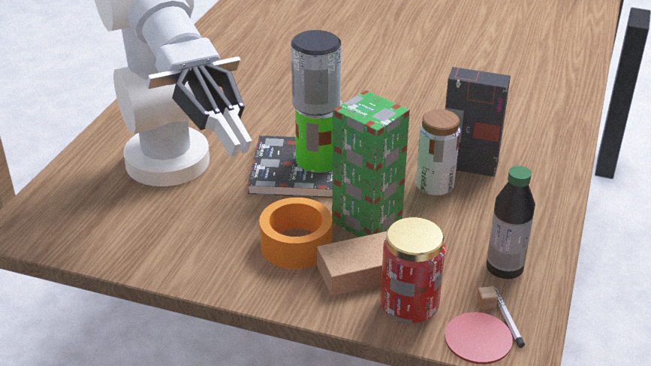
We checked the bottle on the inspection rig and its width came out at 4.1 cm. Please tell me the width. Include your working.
Physical size ≈ 4.1 cm (from the question)
There's nothing to calculate: the width is 4.1 cm.
